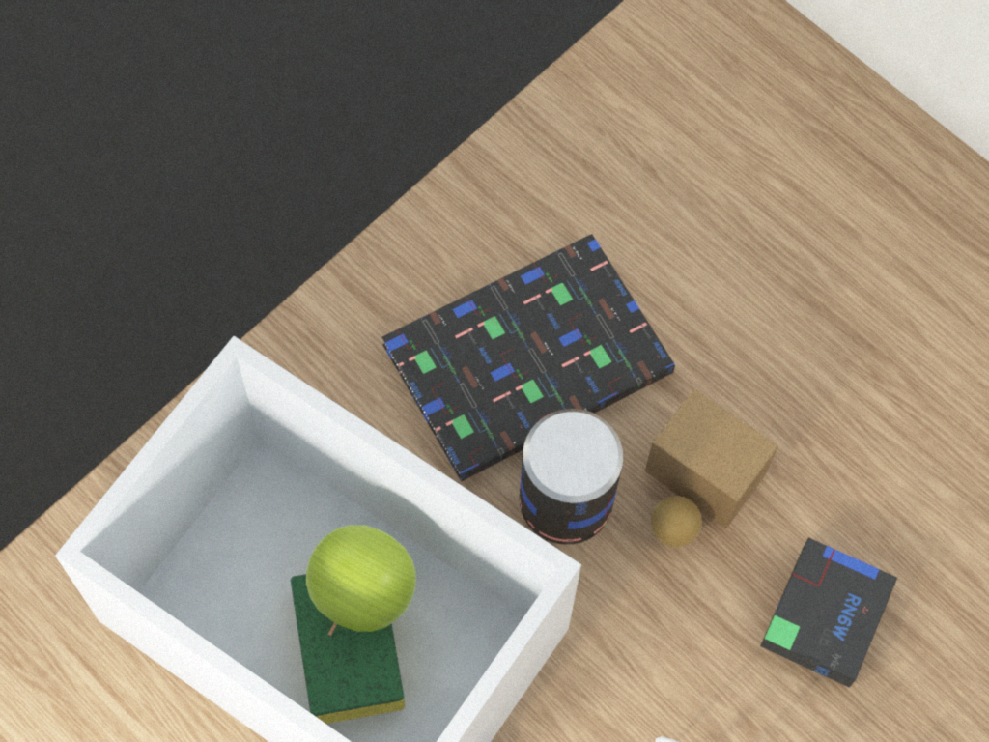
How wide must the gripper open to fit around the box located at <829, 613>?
0.07 m

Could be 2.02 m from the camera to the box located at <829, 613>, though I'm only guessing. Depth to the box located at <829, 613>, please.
1.44 m

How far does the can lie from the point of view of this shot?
1.39 m

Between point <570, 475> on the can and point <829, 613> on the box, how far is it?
0.23 m

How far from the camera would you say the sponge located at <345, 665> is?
1.41 m

